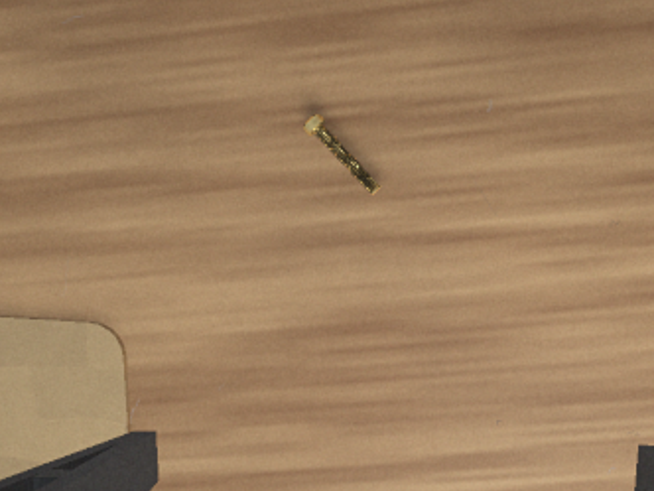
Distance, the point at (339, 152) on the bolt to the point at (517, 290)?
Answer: 2.6 inches
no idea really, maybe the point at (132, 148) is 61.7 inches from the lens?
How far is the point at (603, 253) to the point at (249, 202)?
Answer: 4.2 inches
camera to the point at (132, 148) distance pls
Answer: 9 inches
